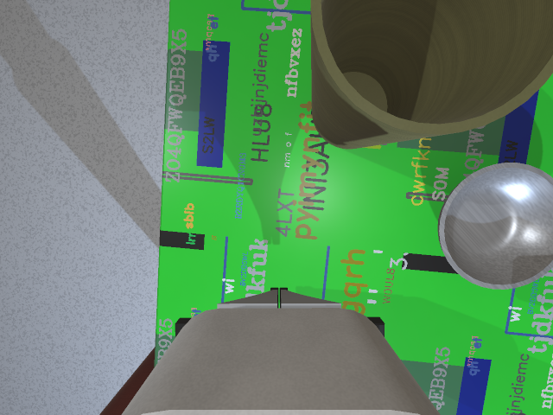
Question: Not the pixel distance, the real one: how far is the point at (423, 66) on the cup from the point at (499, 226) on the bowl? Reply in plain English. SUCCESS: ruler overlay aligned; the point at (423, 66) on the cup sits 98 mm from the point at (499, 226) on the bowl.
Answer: As the crow flies, the point at (423, 66) on the cup to the point at (499, 226) on the bowl is 98 mm.

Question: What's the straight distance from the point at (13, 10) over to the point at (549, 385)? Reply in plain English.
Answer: Measured point to point, the point at (13, 10) and the point at (549, 385) are 1209 mm apart.

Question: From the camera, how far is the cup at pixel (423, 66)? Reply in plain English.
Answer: The distance between the lens and the cup at pixel (423, 66) is 96 mm.

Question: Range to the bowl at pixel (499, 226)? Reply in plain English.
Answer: Relative to the camera, the bowl at pixel (499, 226) sits at a depth of 127 mm.

